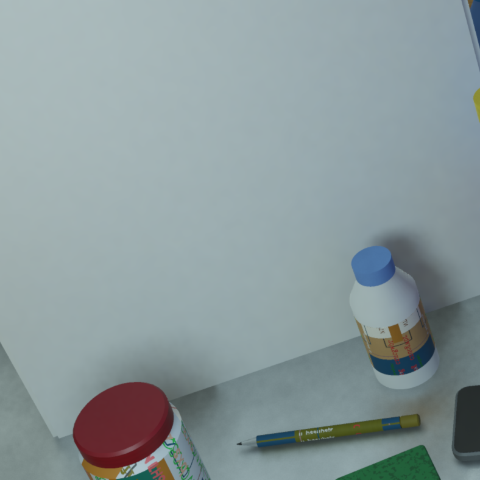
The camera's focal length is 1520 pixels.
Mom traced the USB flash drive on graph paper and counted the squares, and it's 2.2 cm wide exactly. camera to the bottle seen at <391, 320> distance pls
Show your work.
True size ≈ 5.0 cm
Edge pixels: (358, 328), (423, 306)
Size in pixels = √((423 - 358)² + (328 - 306)²) = 69 px
Distance = focal length × true size / size in pixels = 1520 × 5.0 / 69 = 110.1 cm
